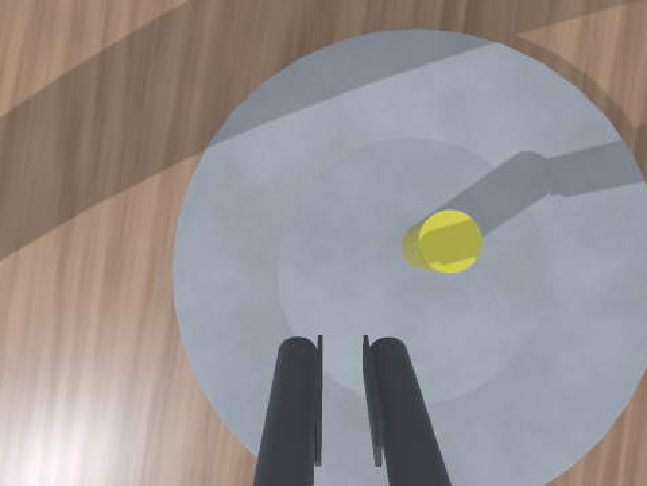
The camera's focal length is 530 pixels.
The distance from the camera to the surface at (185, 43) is 276 millimeters.
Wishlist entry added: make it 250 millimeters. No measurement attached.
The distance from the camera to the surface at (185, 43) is 276 millimeters.
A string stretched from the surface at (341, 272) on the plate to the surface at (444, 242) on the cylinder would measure 77 millimeters.
